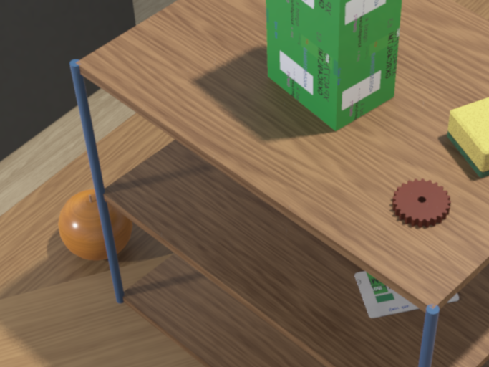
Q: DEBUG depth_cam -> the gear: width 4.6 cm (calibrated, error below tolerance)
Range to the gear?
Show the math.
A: Physical size = 4.6 cm, as given
Endpoints: (392, 203), (450, 203)
Apparent size = 450 - 392 = 58 px
Focal length ≈ 1170 px
Depth = focal length × physical size / apparent size = 1170 × 4.6 / 58 = 92.8 cm
